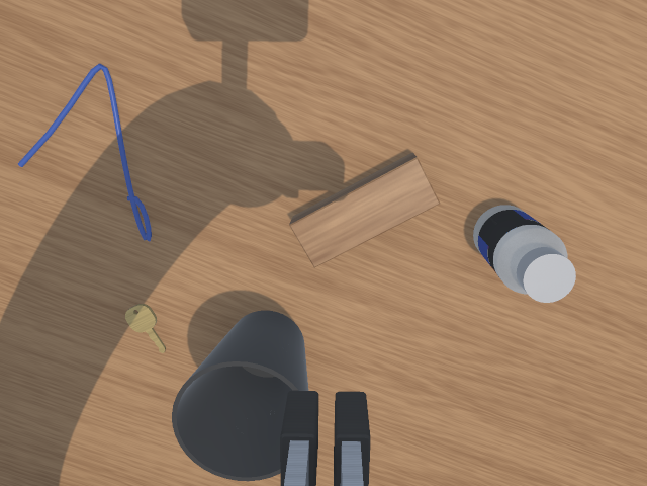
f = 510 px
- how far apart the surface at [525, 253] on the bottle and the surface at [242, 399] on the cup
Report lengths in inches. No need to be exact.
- 9in.
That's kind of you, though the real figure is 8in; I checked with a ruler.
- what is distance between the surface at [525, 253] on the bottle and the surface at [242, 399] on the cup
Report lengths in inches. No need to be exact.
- 8in.
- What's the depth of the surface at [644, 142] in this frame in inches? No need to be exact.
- 12in.
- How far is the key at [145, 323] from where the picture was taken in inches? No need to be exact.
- 14in.
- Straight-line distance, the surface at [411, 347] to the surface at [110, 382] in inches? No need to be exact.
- 9in.
